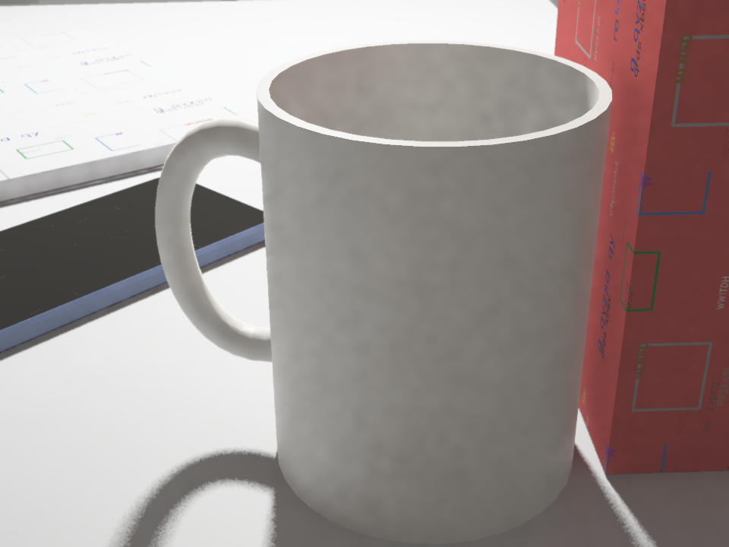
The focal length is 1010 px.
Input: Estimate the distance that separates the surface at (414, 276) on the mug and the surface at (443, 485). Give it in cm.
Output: 5.9
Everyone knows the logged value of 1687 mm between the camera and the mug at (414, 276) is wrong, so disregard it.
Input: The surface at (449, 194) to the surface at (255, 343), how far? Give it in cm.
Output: 10
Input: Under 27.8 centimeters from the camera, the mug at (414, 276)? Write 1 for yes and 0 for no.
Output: 1
